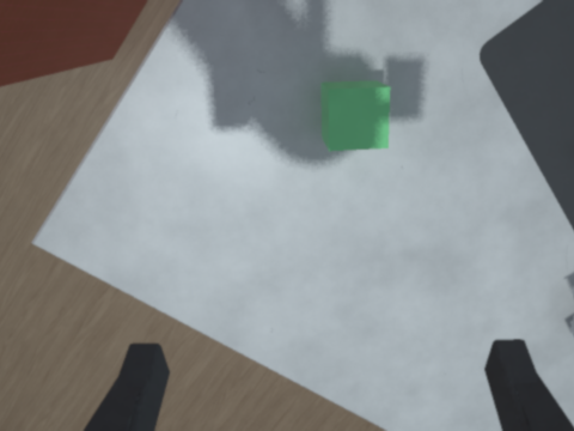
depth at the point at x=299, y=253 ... 40.9 cm
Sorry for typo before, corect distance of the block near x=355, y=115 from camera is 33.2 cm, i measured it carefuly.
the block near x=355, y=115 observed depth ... 33.2 cm
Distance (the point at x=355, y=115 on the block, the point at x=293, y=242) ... 12.1 cm
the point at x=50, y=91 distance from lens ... 111.6 cm
